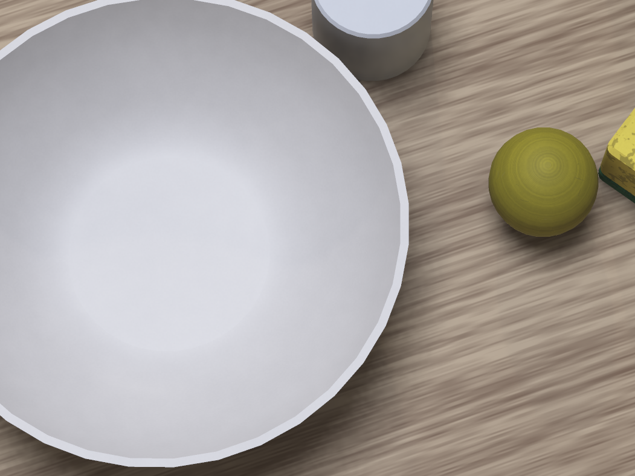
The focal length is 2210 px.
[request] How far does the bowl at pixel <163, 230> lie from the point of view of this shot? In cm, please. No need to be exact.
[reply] 82 cm.
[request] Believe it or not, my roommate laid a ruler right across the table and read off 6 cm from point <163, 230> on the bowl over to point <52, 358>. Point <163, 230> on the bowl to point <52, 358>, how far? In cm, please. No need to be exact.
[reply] 6 cm.
